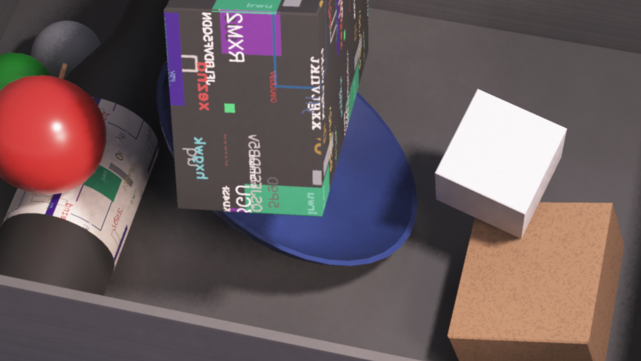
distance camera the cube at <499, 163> 76.7 cm
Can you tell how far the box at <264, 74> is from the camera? 68.4 cm
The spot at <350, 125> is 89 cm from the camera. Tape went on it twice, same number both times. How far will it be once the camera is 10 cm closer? 79 cm
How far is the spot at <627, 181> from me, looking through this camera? 87.4 cm
